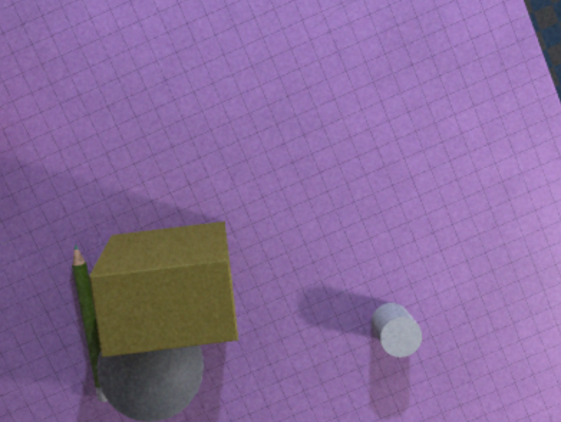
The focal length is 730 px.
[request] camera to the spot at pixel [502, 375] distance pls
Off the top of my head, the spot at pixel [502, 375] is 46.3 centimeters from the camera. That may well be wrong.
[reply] About 44.6 centimeters.
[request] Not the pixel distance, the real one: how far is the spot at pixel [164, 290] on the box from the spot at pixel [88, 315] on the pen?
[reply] About 9.4 centimeters.
